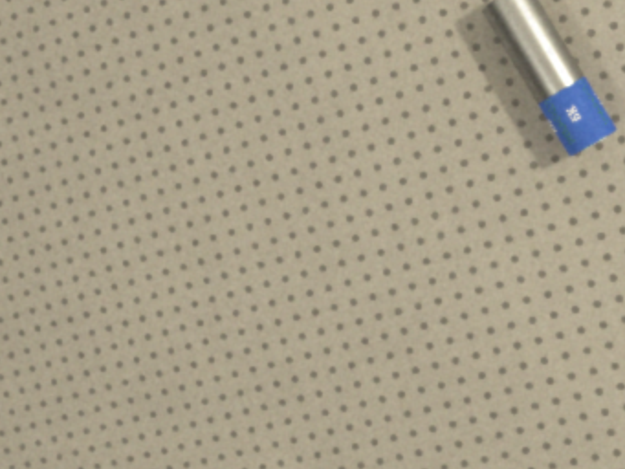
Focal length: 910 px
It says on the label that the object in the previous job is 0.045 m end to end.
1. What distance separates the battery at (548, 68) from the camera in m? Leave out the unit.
0.36
